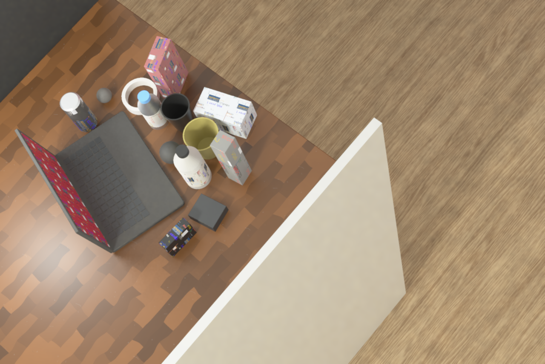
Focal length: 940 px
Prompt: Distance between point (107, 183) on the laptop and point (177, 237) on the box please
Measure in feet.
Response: That's roughly 0.9 ft.

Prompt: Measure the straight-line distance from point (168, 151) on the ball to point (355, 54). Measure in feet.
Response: Roughly 4.3 ft.

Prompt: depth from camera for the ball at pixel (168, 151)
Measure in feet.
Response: It's roughly 7.6 ft from the lens.

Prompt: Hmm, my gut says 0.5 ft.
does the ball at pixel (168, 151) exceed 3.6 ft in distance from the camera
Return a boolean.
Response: True

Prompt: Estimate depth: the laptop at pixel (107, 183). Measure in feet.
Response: 7.7 ft, roughly.

